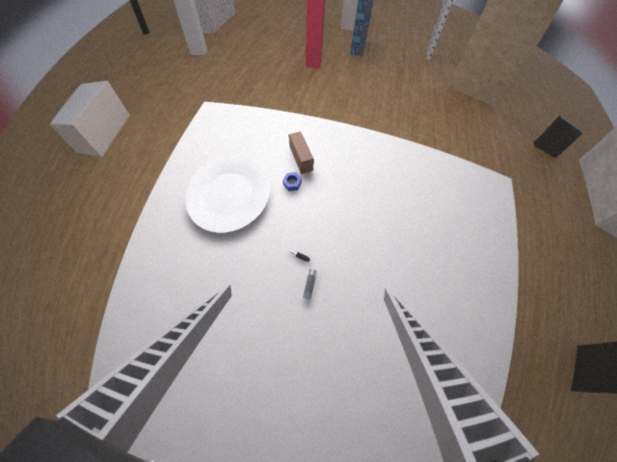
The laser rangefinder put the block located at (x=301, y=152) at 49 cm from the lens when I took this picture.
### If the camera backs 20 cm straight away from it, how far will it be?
69 cm

